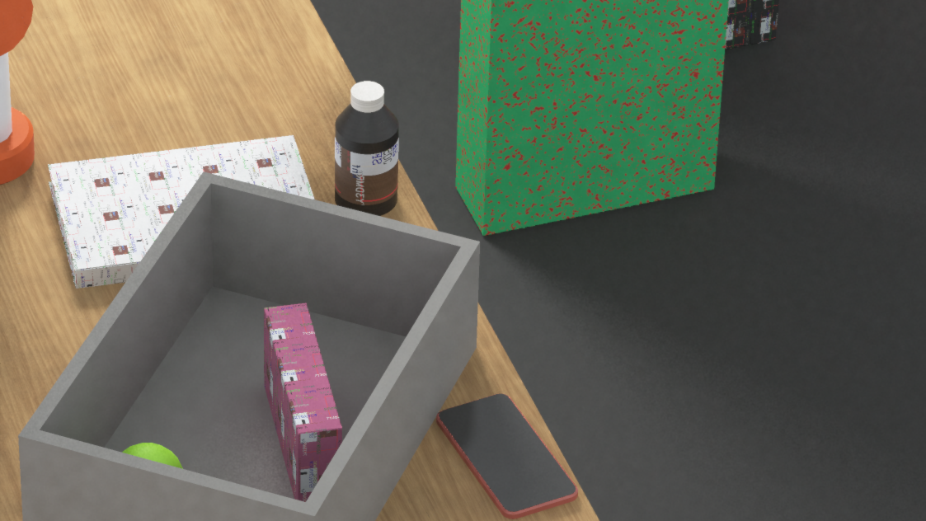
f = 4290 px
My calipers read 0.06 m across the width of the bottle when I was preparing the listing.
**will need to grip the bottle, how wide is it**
0.06 m.

